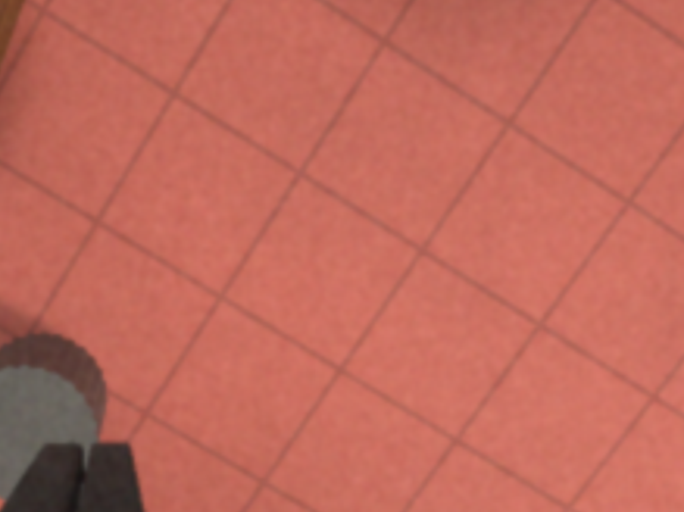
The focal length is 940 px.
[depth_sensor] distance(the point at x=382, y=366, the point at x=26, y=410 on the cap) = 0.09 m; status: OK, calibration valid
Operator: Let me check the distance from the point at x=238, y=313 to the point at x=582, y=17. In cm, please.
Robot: approximately 10.4cm
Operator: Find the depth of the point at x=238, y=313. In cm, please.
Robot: approximately 23.1cm
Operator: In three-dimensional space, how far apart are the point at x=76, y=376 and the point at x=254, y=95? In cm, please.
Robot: approximately 7.8cm
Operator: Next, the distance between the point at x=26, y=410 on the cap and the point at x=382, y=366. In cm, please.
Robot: 9cm
